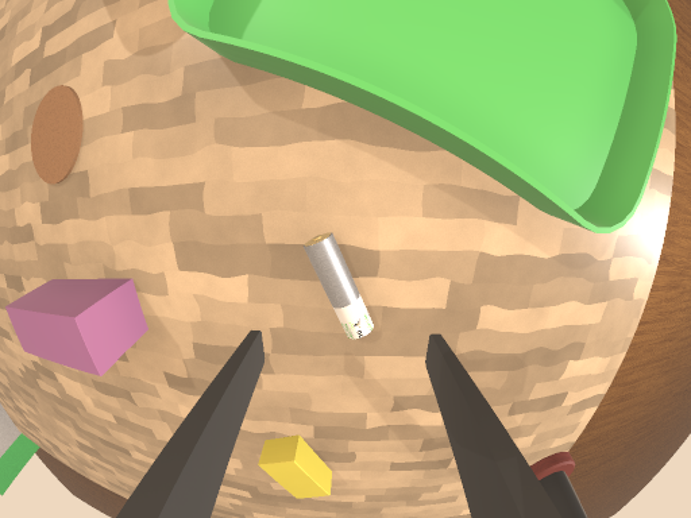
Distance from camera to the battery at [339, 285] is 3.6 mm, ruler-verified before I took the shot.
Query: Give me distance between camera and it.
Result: I think there's been a mix-up: it looks like 169 mm, not 3.6 mm.
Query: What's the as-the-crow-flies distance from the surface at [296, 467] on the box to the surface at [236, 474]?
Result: 128 mm
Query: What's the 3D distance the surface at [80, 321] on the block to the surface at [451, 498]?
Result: 431 mm
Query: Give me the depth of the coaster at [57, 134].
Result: 151 mm
